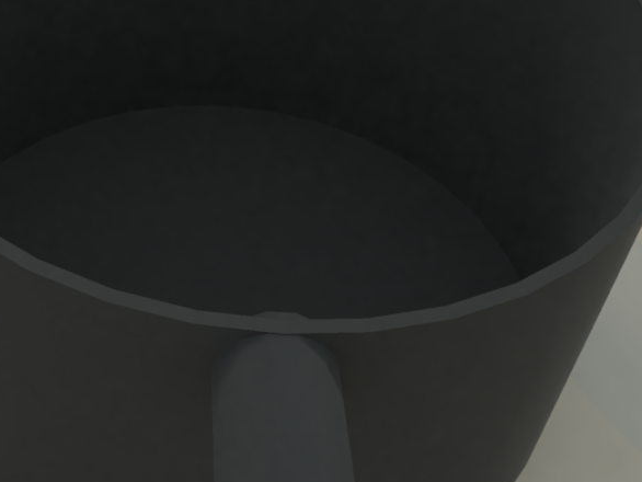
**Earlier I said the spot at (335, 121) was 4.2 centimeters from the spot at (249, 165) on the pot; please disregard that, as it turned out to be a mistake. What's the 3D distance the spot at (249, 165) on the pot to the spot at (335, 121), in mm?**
31

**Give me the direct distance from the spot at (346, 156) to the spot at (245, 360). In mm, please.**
180

